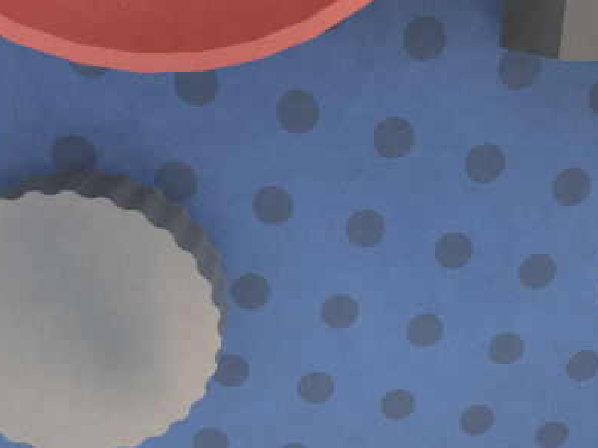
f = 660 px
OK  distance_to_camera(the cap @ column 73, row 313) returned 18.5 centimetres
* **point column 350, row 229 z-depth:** 20.4 centimetres
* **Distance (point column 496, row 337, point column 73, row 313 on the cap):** 13.2 centimetres
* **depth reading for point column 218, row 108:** 19.1 centimetres
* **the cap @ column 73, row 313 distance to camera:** 18.5 centimetres
